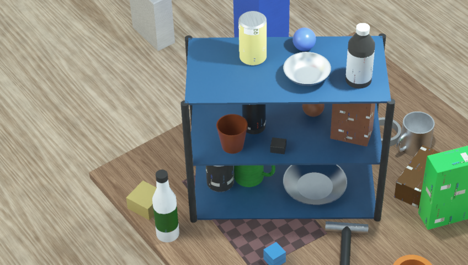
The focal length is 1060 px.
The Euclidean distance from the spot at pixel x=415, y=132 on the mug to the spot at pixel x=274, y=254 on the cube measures 0.54 m.
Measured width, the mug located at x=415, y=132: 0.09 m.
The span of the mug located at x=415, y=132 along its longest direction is 0.13 m.
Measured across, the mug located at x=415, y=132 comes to 0.09 m.
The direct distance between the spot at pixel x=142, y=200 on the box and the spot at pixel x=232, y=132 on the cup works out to 0.34 m.
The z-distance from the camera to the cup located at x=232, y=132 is 2.88 m.
